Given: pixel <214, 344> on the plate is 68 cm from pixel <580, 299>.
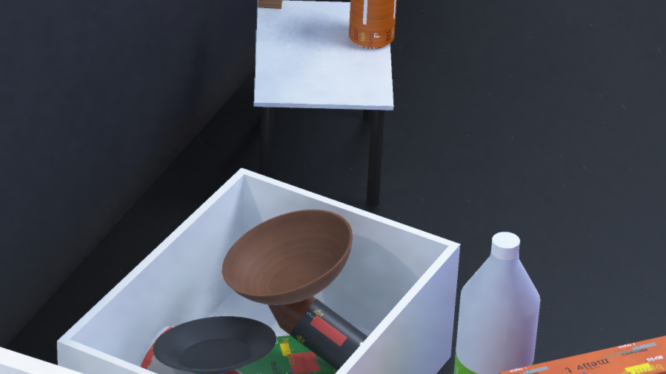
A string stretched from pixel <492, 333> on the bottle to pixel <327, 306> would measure 50 cm.
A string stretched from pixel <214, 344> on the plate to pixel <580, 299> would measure 68 cm.
